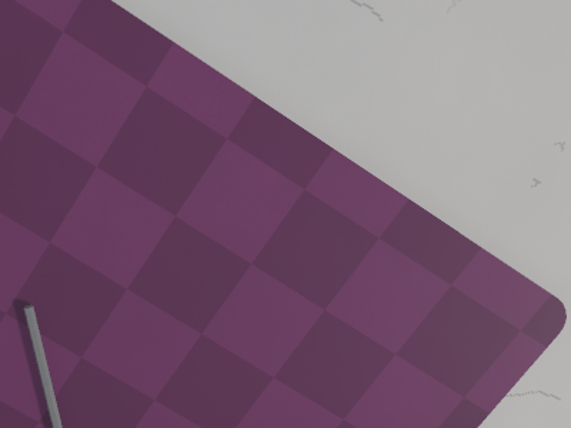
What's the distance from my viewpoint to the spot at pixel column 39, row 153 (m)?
0.191 m
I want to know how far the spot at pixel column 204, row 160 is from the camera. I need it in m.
0.199 m
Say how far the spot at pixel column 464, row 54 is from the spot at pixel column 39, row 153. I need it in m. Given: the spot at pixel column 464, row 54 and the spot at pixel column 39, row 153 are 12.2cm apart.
0.122 m
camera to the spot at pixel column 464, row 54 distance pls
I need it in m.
0.205 m
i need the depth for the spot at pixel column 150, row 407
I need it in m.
0.215 m
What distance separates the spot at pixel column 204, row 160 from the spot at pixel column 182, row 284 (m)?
0.038 m
